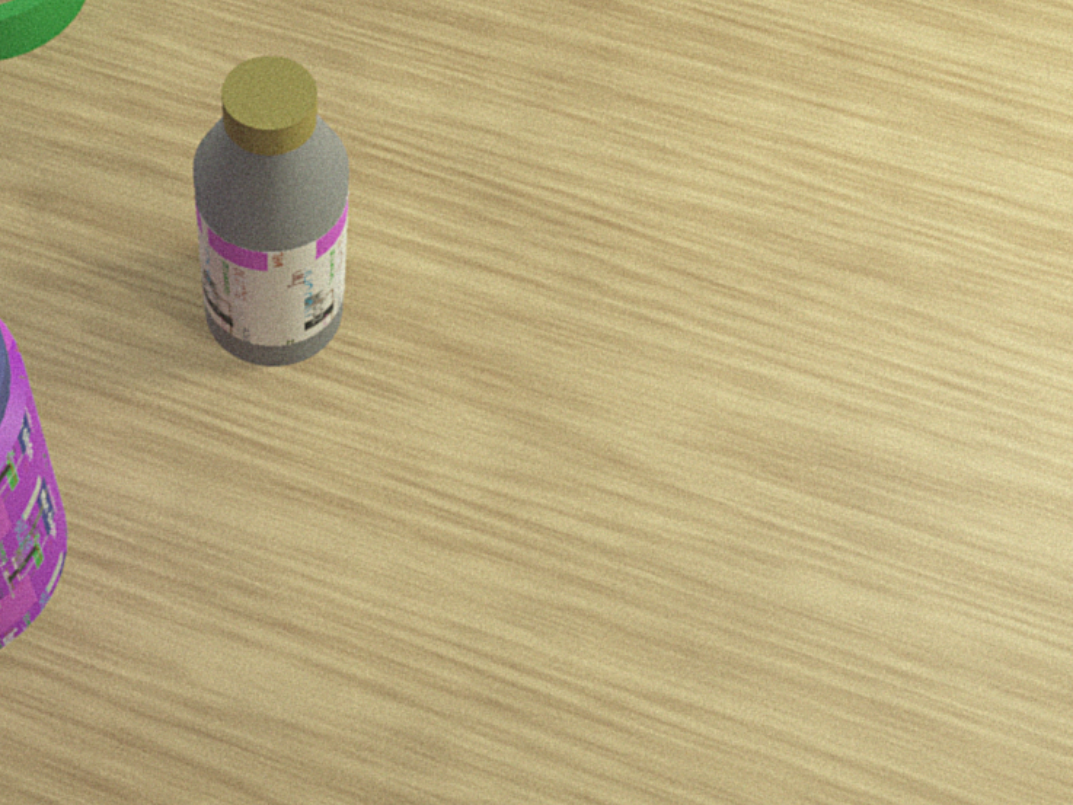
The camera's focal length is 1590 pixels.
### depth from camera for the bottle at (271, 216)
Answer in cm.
The range from the camera to the bottle at (271, 216) is 51.1cm.

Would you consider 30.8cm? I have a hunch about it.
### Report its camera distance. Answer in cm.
The camera depth at the bottle at (271, 216) is 51.1cm.

